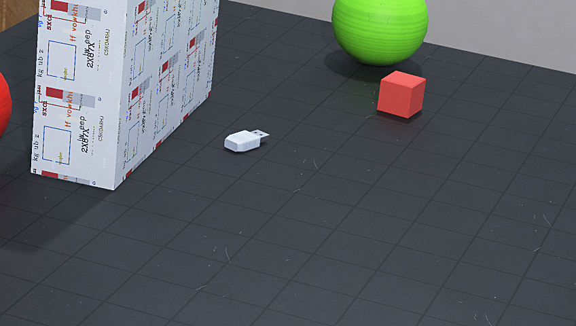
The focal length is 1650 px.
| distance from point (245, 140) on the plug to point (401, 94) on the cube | 0.156 m |
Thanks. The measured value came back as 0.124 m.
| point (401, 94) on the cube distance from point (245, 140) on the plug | 0.124 m |
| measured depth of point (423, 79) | 1.02 m |
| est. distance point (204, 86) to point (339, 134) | 0.089 m |
